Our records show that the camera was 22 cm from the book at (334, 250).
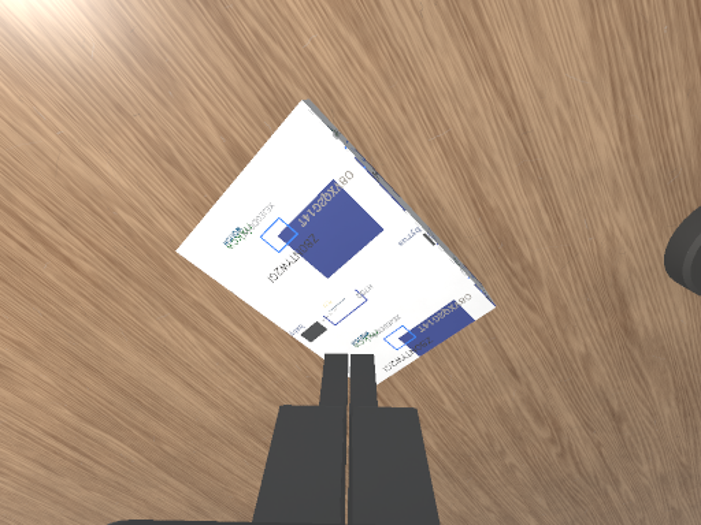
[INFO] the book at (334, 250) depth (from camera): 22 cm
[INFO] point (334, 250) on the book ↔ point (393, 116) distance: 10 cm
